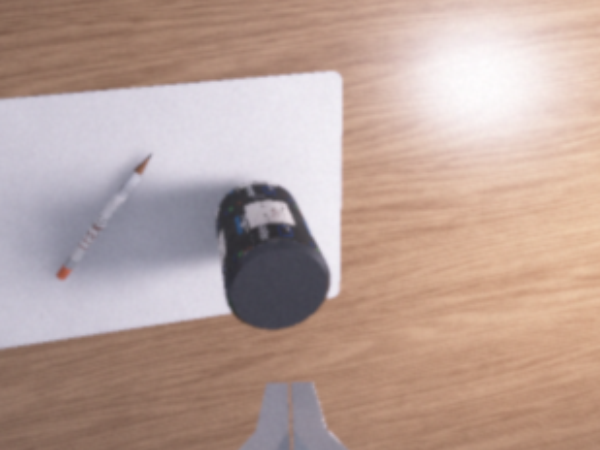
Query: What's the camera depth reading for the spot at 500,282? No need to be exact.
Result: 52 cm
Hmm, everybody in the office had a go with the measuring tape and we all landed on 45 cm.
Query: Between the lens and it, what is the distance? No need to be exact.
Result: 45 cm
